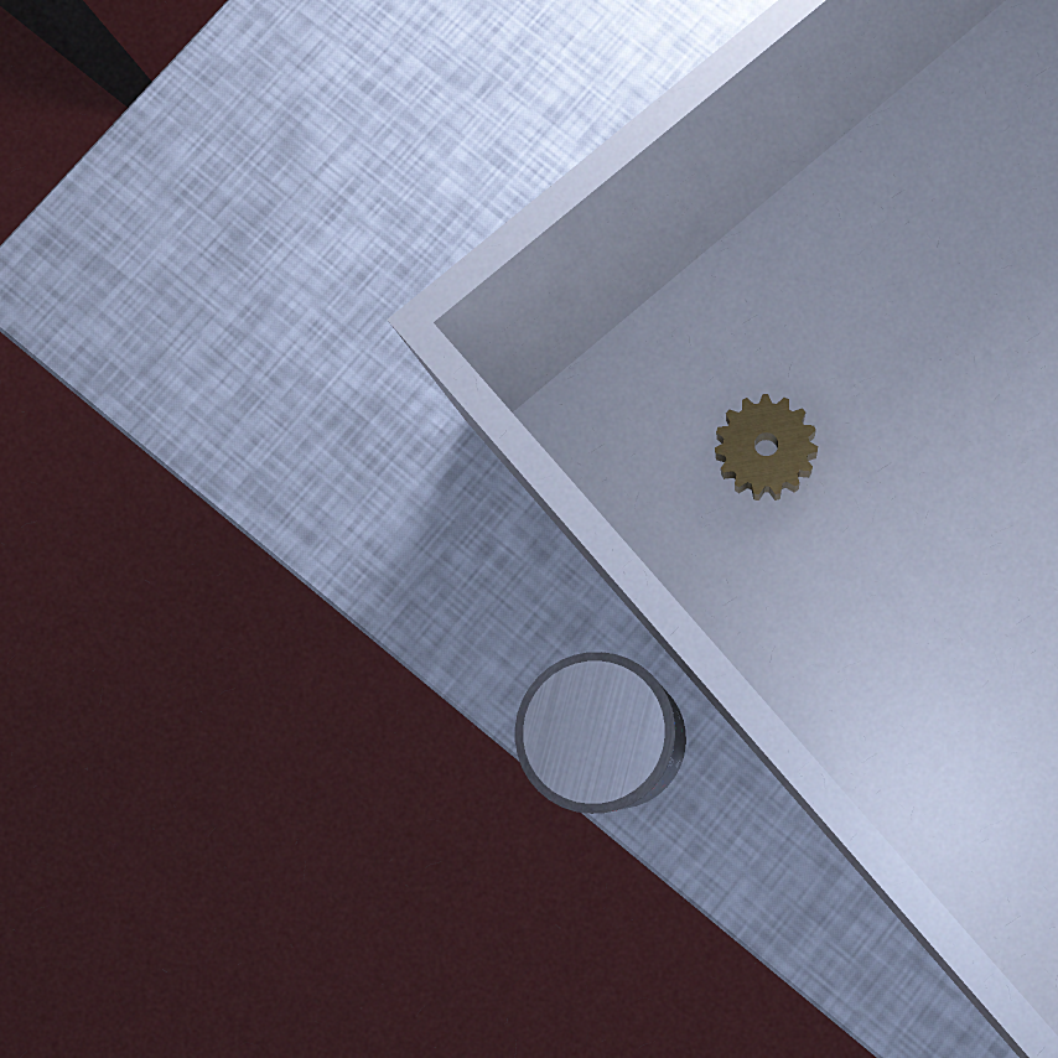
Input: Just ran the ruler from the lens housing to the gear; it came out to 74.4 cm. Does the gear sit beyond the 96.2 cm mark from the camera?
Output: nope
